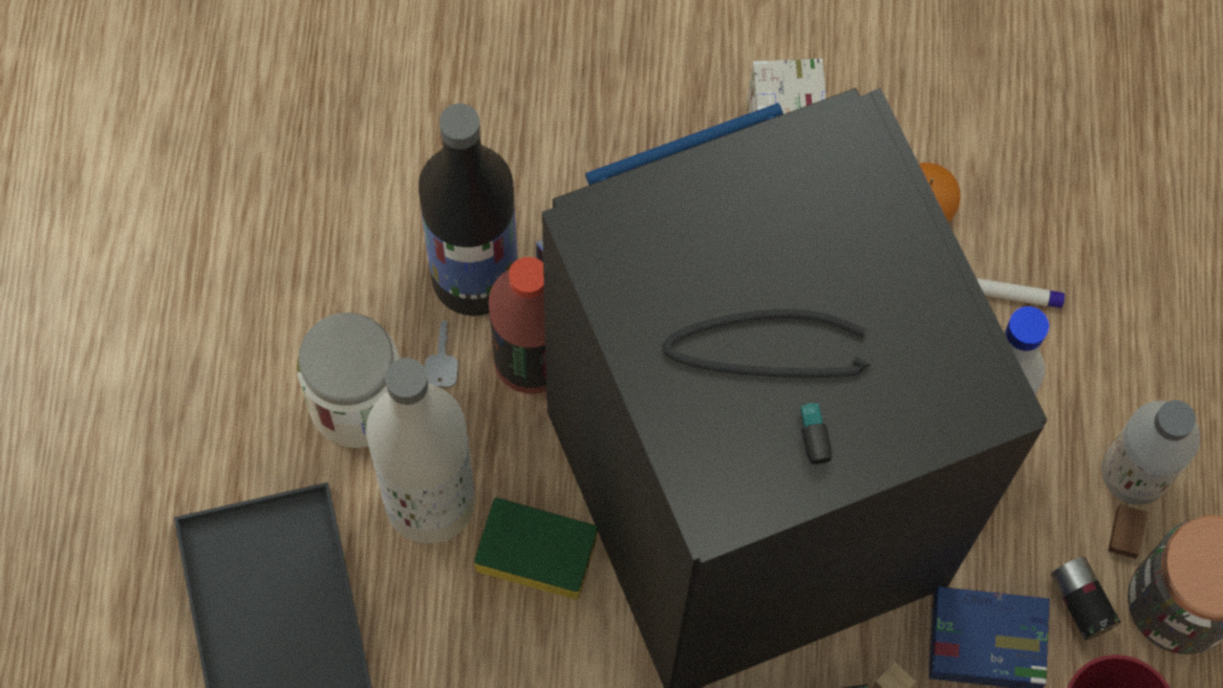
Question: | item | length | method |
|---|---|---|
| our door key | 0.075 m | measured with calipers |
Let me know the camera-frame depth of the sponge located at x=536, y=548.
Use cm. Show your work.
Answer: Physical span ≈ 9.1 cm
Edges: (482, 533), (589, 563)
Span in pixels = sqrt((589 - 482)^2 + (563 - 533)^2) = 111 px
Focal length ≈ 2290 px
Distance from the camera = focal length * physical span / span in pixels = 2290 * 9.1 / 111 = 187.7 cm
